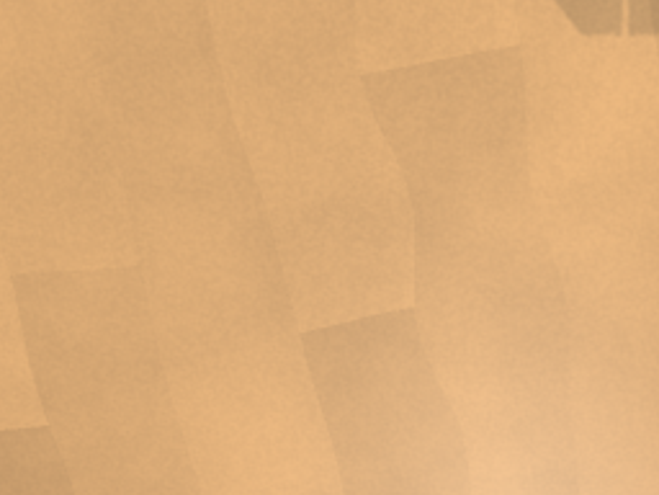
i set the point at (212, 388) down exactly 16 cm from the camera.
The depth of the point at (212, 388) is 16 cm.
